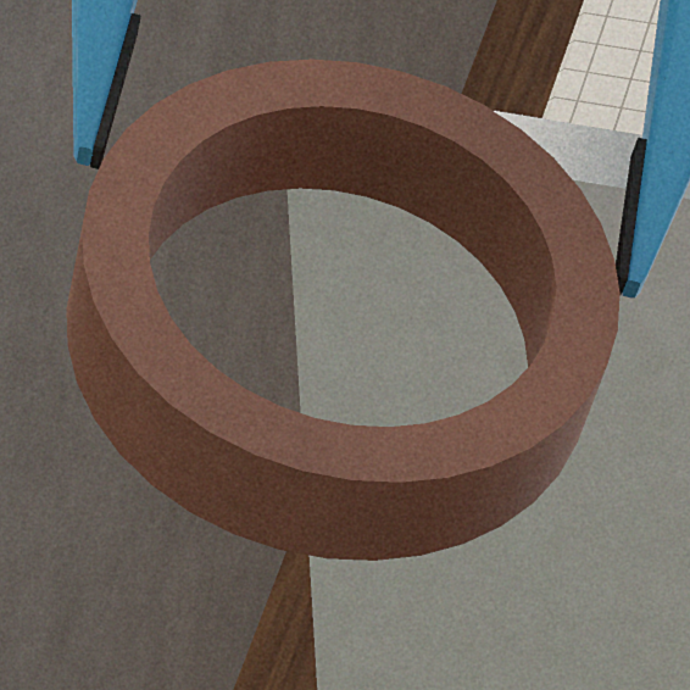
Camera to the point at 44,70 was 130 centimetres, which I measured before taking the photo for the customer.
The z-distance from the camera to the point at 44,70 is 130 centimetres.
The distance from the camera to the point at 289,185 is 62.7 centimetres.
